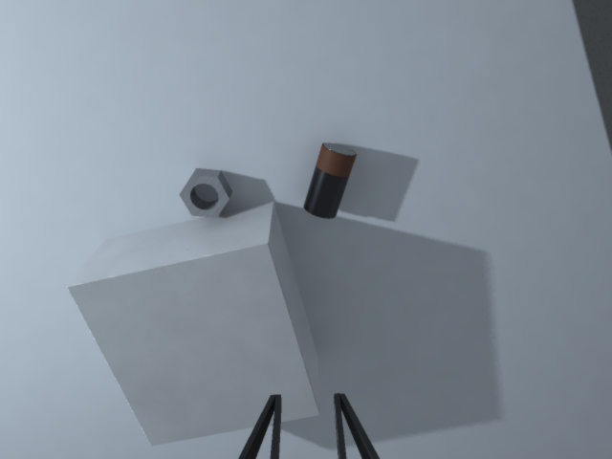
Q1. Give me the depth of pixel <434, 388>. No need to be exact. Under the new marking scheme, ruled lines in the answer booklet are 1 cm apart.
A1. The depth is 45 cm.

